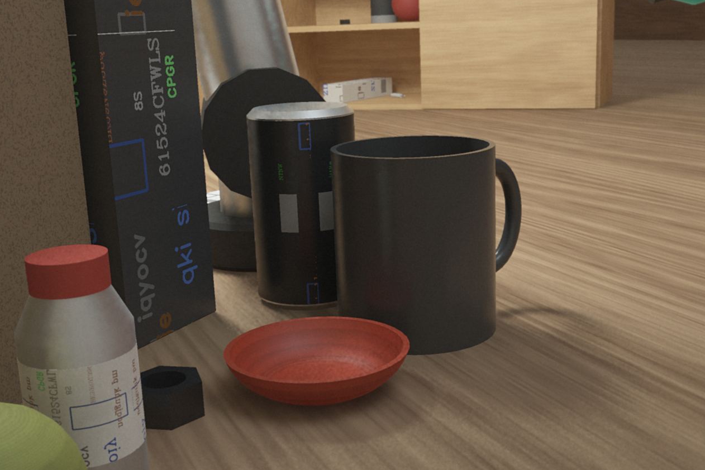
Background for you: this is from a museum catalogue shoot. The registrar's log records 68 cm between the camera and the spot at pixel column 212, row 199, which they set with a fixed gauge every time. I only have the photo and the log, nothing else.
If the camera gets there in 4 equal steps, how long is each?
17 cm
